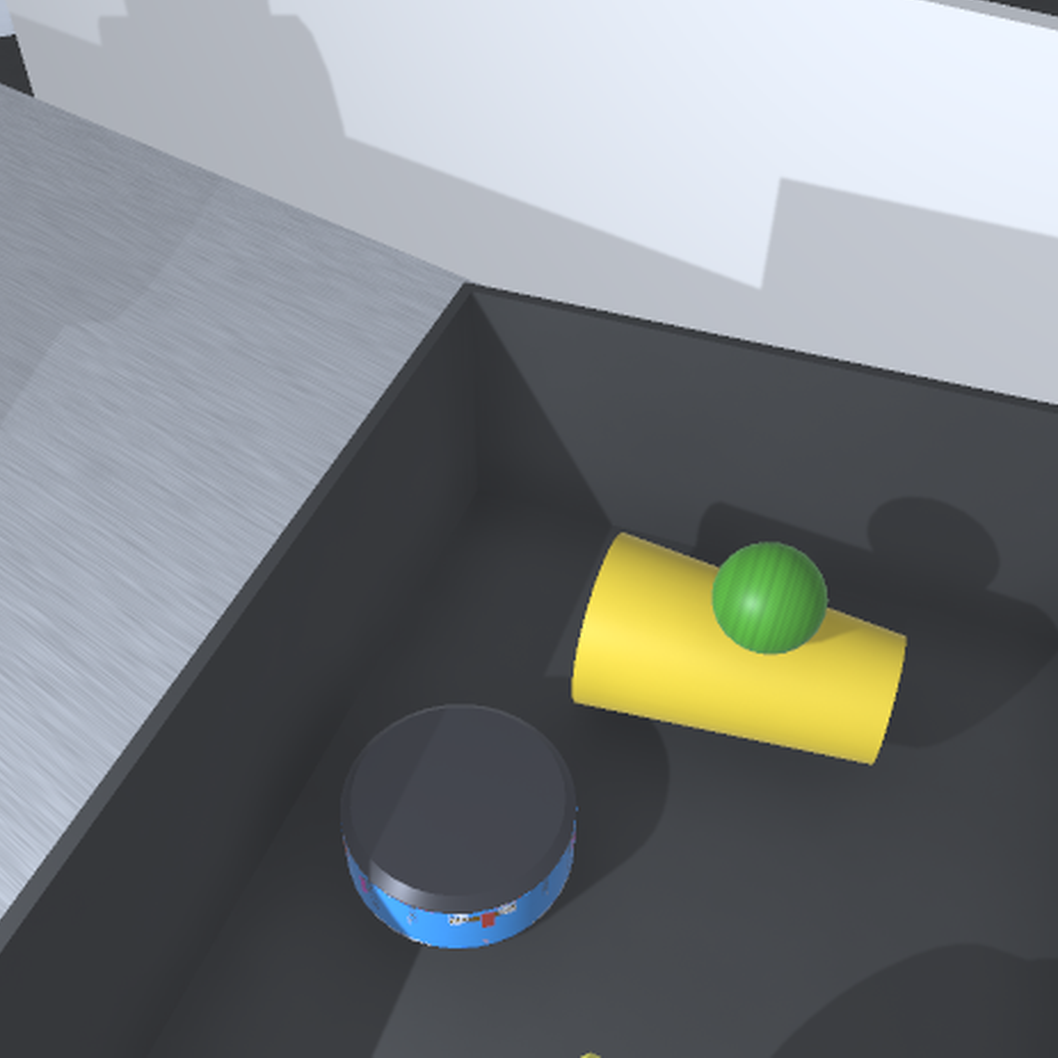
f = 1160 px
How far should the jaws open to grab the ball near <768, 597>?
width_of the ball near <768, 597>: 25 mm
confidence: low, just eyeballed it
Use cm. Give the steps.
Depth: about 40.0 cm
Opposite edges: (729, 559), (808, 638)
Size in pixels = sqrt((808 - 729)^2 + (638 - 559)^2) = 112 px
Real size = depth * size in pixels / focal length = 40.0 * 112 / 1160 = 3.9 cm
